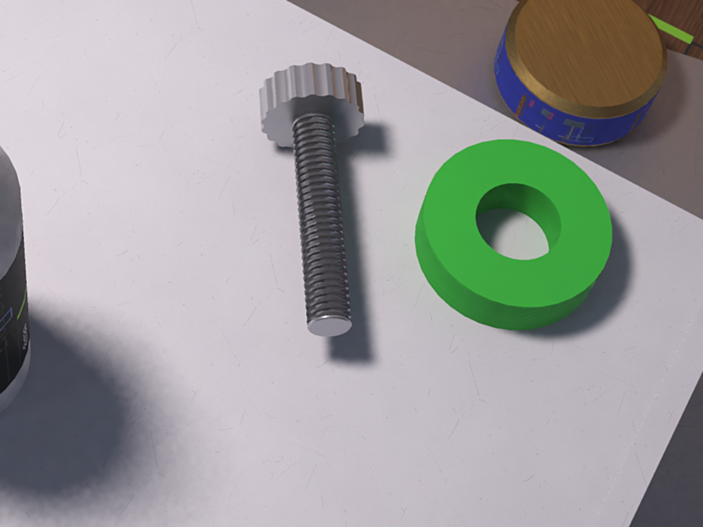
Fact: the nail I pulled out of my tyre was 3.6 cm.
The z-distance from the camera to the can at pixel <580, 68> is 84.2 cm.
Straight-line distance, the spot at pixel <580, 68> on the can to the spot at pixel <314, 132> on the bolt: 27.4 cm.
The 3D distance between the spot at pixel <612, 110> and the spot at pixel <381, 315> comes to 27.7 cm.
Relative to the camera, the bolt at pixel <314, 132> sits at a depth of 60.6 cm.
